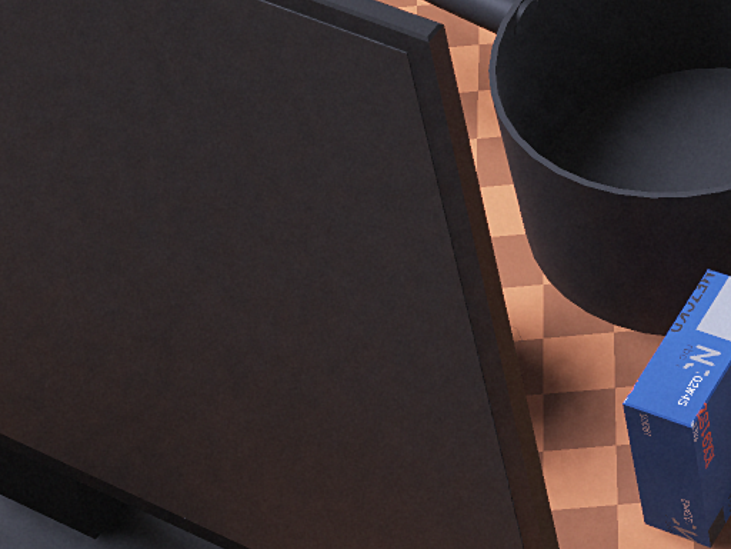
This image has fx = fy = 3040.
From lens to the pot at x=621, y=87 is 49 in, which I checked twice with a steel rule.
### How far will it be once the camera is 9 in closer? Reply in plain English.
That would be 40 in.

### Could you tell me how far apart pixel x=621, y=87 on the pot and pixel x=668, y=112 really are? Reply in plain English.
Going straight from pixel x=621, y=87 on the pot to pixel x=668, y=112 covers 1 in.

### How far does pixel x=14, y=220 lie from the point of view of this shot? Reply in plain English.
Seen from the camera, pixel x=14, y=220 lies at a depth of 38 in.

